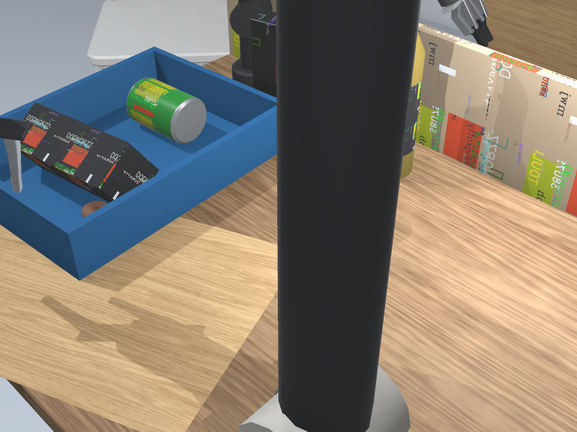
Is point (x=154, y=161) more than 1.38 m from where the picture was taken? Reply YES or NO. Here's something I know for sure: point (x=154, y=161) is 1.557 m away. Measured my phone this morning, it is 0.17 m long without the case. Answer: YES.
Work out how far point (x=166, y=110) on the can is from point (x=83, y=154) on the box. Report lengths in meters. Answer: I get 0.254 m.
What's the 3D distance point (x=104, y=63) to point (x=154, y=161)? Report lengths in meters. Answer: It comes to 1.392 m.
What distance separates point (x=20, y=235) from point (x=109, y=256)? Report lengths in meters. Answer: It comes to 0.182 m.
